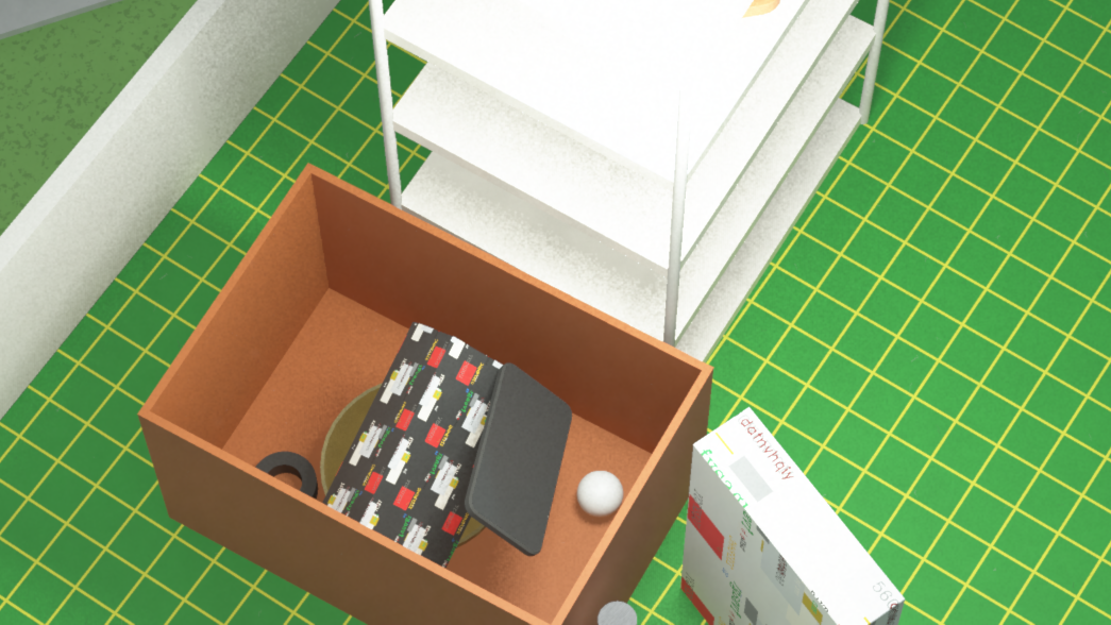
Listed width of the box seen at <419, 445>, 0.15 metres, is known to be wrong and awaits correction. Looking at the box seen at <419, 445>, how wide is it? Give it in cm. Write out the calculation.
Depth ~ 252.7 cm
Edge pixels: (367, 411), (473, 464)
Apparent size = sqrt((473 - 367)**2 + (464 - 411)**2) = 119 px
Focal length ~ 3110 px
Real size = depth * apparent size / focal length = 252.7 * 119 / 3110 = 9.7 cm
